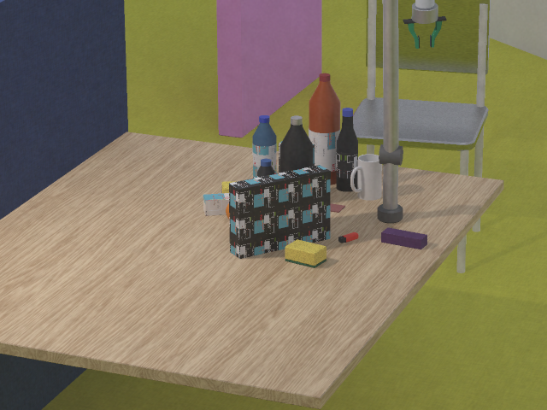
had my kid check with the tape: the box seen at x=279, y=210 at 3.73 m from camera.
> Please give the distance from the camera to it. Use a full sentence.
The box seen at x=279, y=210 is at a depth of 3.73 m.
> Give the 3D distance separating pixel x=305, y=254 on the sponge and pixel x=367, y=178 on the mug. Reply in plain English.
Straight-line distance, pixel x=305, y=254 on the sponge to pixel x=367, y=178 on the mug: 0.36 m.
